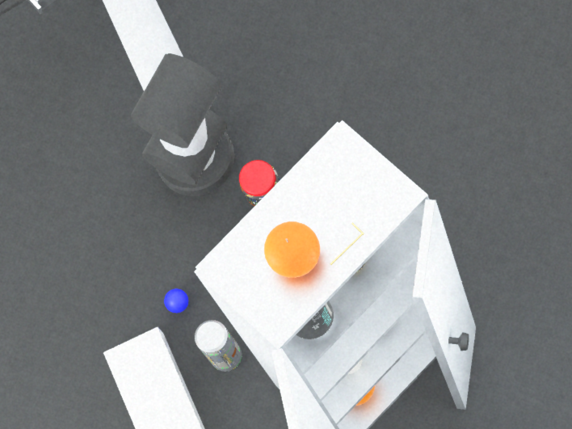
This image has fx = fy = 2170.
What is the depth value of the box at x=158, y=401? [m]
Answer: 3.52 m.
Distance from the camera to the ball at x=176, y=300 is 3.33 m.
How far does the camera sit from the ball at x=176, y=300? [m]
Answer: 3.33 m.
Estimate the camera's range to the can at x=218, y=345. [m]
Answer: 3.2 m.
